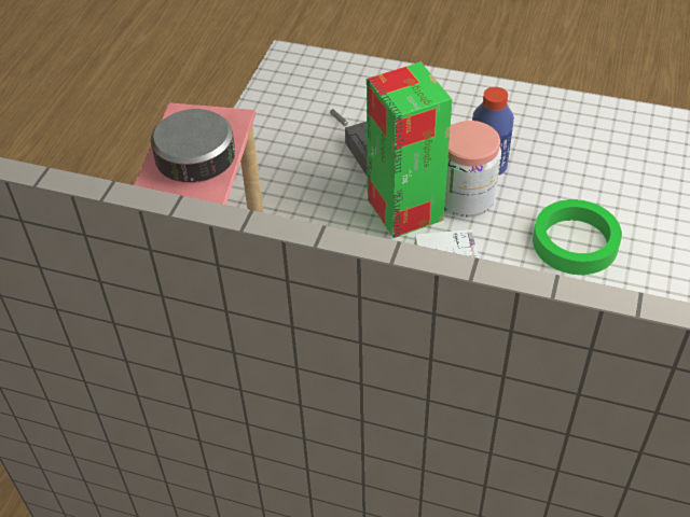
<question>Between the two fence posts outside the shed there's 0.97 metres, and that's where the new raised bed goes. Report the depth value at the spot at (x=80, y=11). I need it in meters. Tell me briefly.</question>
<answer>It's 3.034 metres away.</answer>
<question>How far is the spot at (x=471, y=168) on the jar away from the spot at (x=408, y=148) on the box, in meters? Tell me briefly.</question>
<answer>~0.1 metres</answer>
